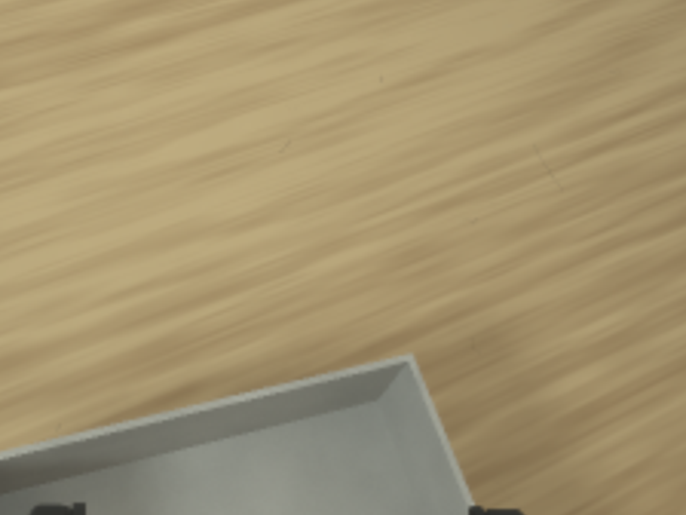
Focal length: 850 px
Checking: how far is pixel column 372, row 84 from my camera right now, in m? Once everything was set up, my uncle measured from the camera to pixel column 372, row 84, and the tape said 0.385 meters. 0.385
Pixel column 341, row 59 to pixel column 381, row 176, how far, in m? 0.064
